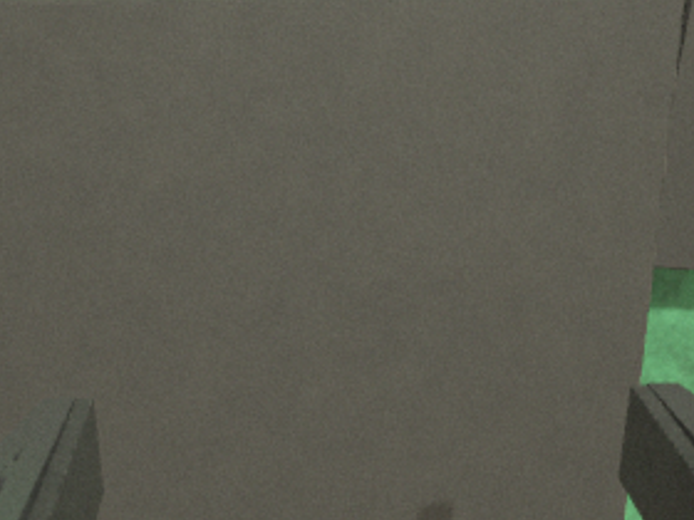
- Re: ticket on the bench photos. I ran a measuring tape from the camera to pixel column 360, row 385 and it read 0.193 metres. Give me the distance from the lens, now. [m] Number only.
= 0.193
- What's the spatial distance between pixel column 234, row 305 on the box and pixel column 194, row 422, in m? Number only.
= 0.027
